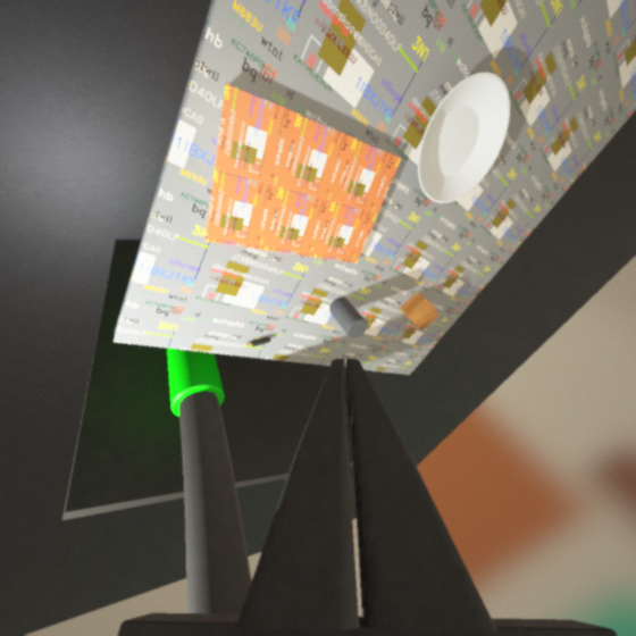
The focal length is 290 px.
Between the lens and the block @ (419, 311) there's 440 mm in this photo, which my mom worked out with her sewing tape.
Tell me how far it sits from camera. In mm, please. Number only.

440

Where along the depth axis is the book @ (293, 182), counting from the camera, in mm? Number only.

267

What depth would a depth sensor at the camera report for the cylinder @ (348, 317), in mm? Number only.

364

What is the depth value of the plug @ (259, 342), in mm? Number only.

371

